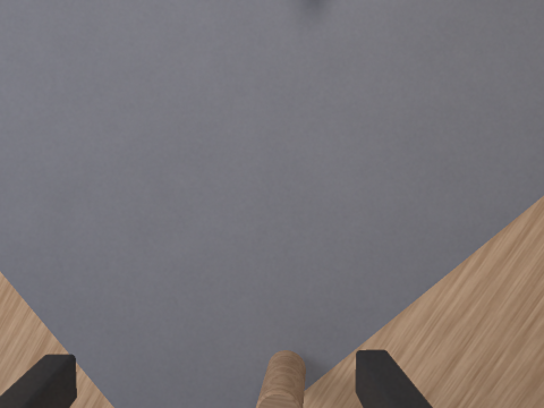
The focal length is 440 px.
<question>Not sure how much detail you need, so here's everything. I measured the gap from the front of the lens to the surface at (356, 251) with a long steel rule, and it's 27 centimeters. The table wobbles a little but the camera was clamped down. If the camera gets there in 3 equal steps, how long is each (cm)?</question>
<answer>9 centimeters</answer>
